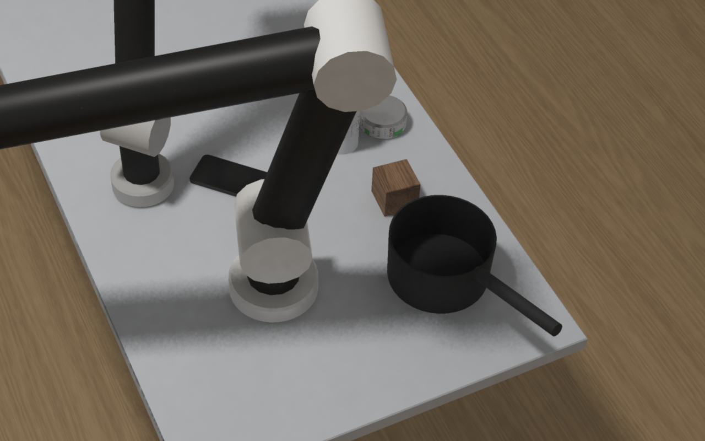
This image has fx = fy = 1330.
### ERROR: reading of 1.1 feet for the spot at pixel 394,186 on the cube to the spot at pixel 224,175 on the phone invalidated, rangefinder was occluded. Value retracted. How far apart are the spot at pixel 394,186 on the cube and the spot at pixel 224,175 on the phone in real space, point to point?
about 1 foot

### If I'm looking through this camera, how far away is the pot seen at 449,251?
about 7.2 feet

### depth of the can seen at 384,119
about 7.7 feet

